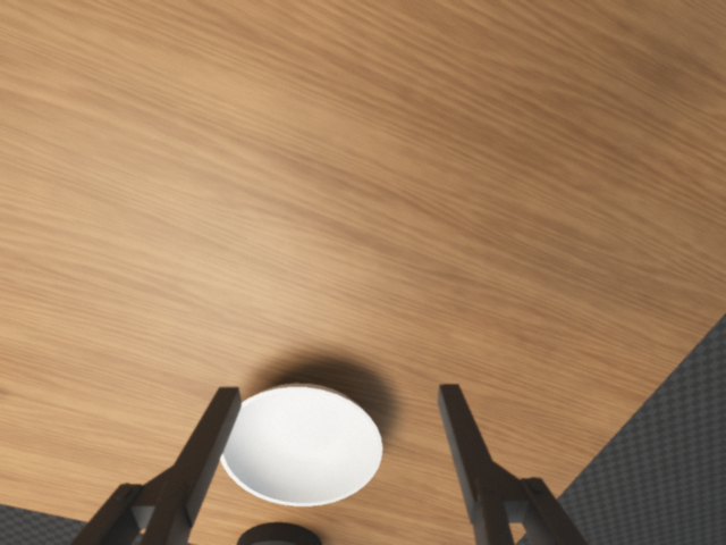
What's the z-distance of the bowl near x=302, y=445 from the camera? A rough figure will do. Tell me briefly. Roughly 12 inches.
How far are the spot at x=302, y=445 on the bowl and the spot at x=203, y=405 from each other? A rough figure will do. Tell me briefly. Looks like 4 inches.
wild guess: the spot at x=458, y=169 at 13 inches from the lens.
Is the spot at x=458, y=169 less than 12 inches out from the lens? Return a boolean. True
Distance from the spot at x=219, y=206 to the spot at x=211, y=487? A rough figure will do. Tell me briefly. About 10 inches apart.
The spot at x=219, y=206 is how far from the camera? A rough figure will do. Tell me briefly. I'd estimate 9 inches.
